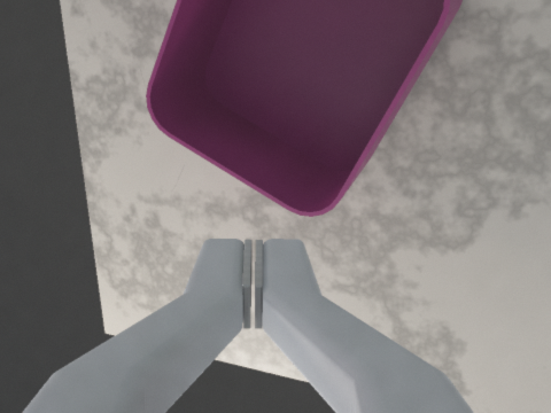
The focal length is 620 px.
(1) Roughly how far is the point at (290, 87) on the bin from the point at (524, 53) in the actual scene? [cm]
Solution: About 13.1 cm
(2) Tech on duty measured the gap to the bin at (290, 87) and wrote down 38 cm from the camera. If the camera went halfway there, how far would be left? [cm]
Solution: 19 cm
